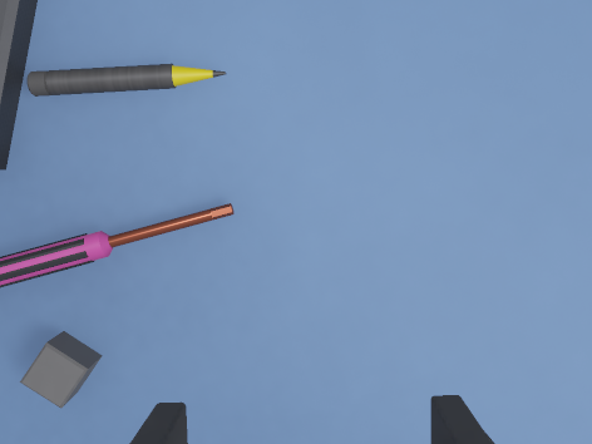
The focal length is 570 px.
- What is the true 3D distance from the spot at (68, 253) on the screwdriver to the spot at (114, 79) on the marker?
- Roughly 8.1 centimeters.
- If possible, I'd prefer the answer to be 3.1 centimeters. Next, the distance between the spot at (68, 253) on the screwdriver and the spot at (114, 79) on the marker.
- Roughly 8.1 centimeters.
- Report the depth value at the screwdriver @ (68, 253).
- Roughly 26.1 centimeters.
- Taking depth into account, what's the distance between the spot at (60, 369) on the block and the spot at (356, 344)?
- Roughly 13.6 centimeters.
